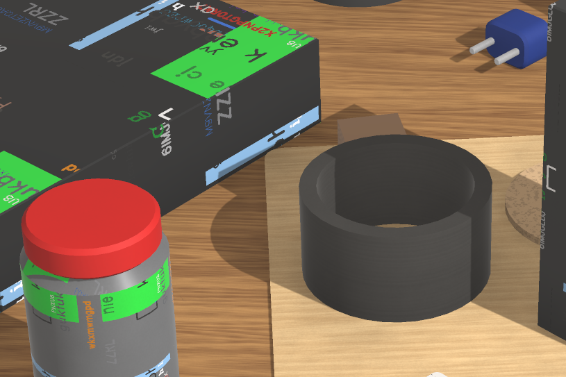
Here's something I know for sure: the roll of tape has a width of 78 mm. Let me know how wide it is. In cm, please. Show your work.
Real span = 7.8 cm (from the question)
No estimate is needed, so the answer is 7.8 cm.
